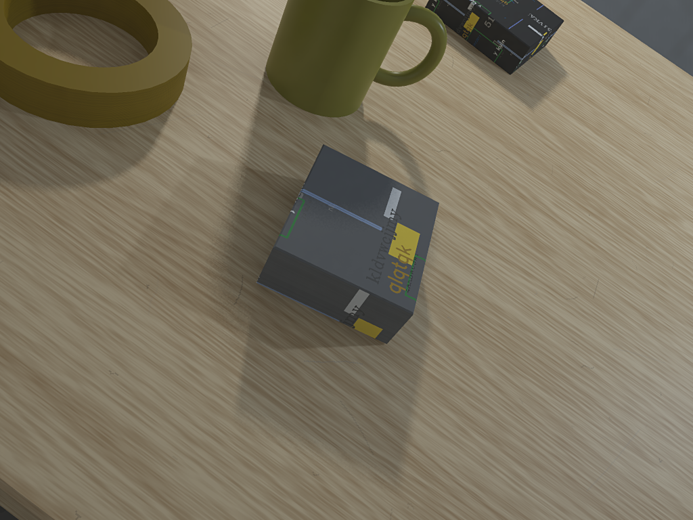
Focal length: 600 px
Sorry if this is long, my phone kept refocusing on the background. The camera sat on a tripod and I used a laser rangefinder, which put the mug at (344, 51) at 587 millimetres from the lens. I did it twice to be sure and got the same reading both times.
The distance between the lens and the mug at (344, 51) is 587 millimetres.
